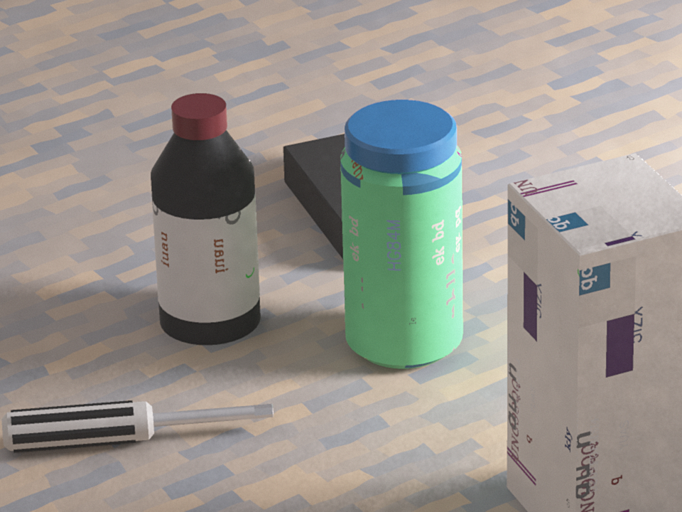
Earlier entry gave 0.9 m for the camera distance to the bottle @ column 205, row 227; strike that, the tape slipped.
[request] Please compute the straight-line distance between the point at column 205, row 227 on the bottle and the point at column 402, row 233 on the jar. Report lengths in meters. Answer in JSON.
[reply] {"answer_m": 0.1}
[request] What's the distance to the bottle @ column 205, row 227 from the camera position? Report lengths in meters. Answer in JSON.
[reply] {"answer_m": 1.7}
